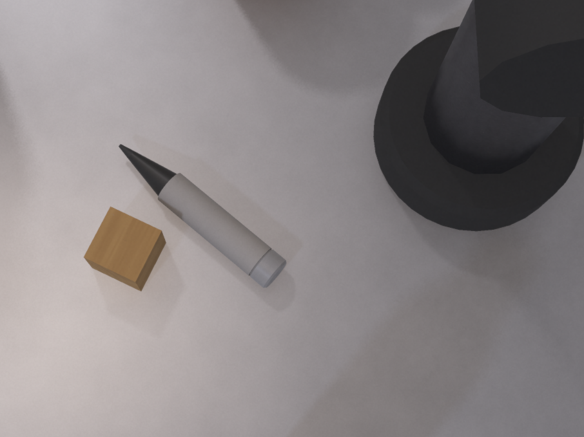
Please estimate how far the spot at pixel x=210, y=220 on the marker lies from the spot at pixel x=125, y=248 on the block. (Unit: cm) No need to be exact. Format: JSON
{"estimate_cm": 5}
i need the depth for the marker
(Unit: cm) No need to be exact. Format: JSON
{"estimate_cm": 52}
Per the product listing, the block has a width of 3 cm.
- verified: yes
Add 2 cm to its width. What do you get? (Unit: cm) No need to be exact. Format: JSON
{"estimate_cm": 5}
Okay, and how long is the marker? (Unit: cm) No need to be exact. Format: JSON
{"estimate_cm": 10}
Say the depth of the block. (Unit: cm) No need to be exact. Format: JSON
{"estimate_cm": 46}
